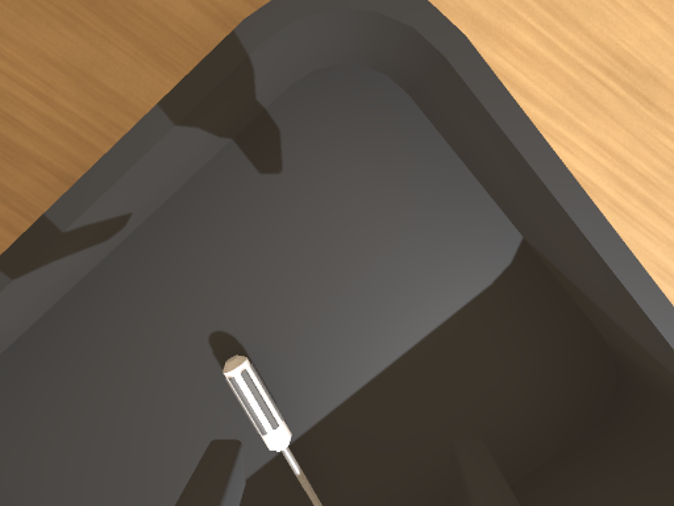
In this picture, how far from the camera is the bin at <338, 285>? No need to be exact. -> Around 0.18 metres.
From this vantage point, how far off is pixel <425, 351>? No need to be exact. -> Around 0.18 metres.
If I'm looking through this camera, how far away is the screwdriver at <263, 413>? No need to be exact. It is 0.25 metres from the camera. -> 0.25 metres.
